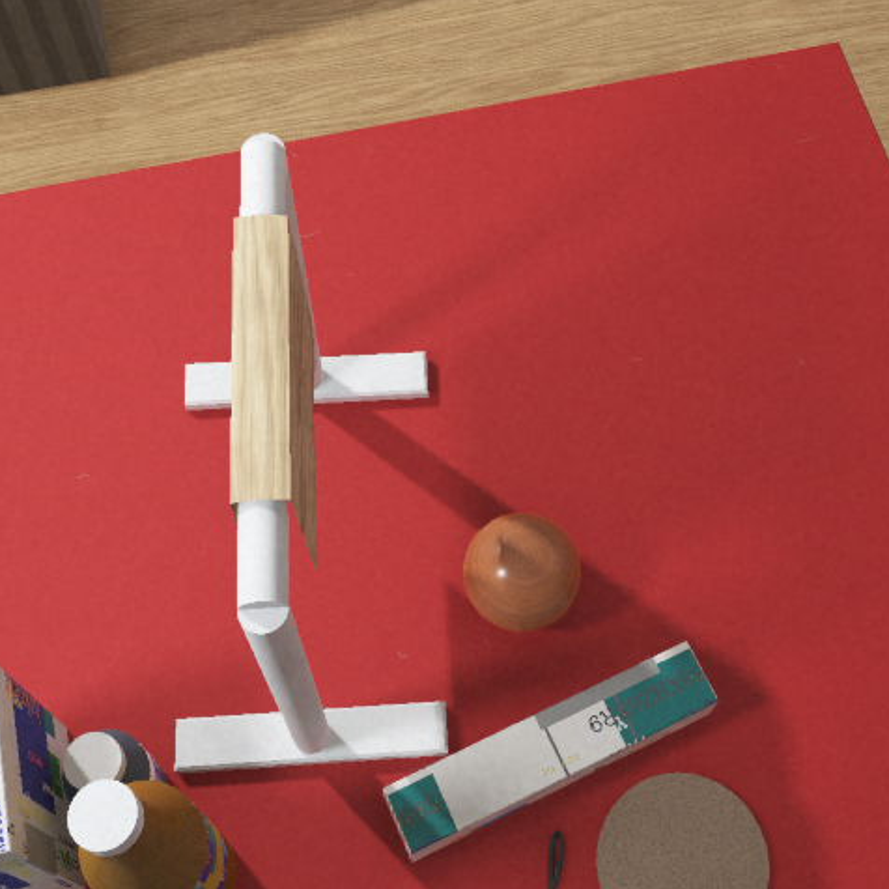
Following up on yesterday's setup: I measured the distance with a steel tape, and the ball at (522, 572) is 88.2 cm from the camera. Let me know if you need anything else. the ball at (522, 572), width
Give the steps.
Depth = 88.2 cm (given)
Edge pixels: (464, 571), (579, 571)
Apparent size = 579 - 464 = 115 px
Focal length ≈ 1480 px
Real size = depth * apparent size / focal length = 88.2 * 115 / 1480 = 6.9 cm
